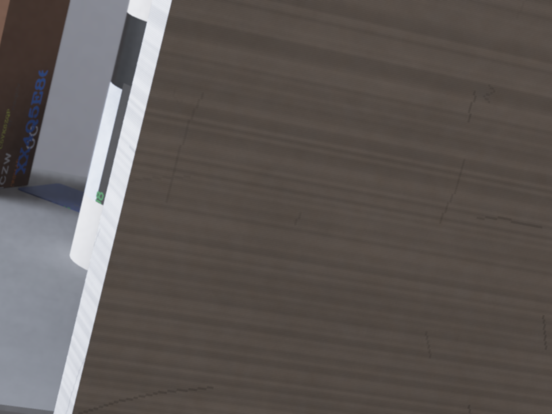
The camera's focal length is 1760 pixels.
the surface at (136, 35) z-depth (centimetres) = 100.5
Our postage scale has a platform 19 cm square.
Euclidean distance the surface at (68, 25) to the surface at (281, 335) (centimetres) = 369.8
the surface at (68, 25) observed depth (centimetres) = 419.8
